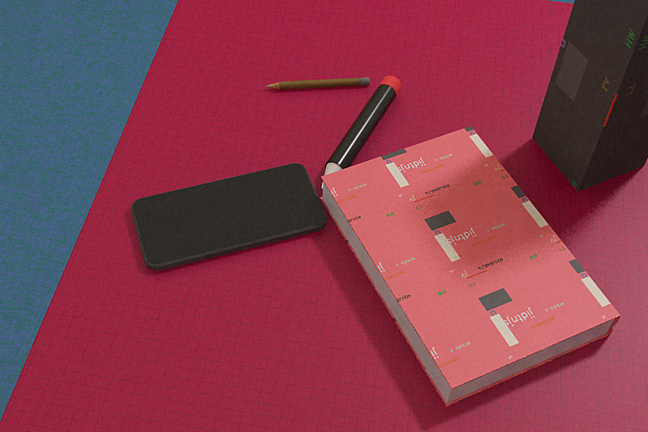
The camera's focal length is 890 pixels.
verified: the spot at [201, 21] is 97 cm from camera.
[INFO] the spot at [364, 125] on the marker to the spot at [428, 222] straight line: 13.5 cm.
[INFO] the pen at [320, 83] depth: 90.5 cm.
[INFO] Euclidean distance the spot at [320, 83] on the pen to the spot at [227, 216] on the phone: 19.5 cm.
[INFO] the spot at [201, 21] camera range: 97 cm.
